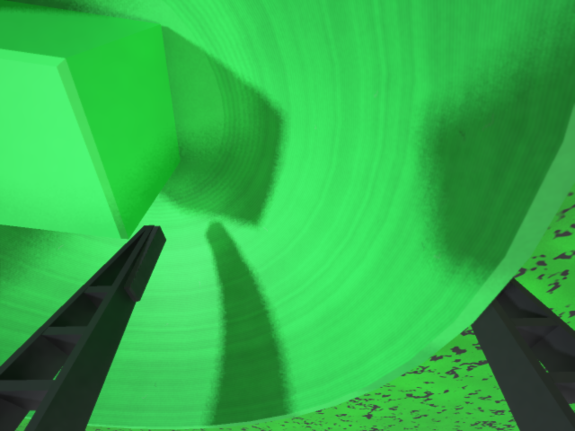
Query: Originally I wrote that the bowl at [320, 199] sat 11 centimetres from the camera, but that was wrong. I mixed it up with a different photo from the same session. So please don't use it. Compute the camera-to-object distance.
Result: The depth is 8.6 centimetres.
